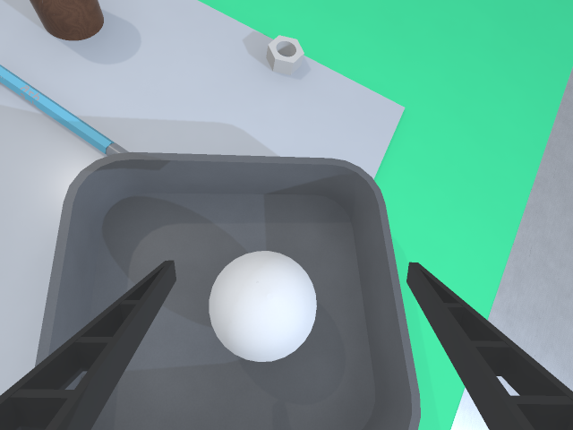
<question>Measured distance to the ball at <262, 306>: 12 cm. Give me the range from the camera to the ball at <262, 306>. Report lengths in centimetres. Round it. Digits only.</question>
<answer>12</answer>
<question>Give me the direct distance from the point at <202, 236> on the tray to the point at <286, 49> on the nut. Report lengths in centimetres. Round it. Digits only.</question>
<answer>13</answer>
